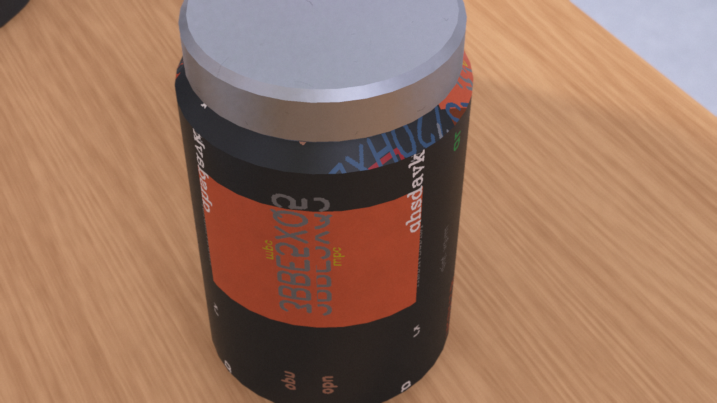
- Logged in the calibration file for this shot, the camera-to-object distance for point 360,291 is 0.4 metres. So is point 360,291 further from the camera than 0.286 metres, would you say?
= Yes
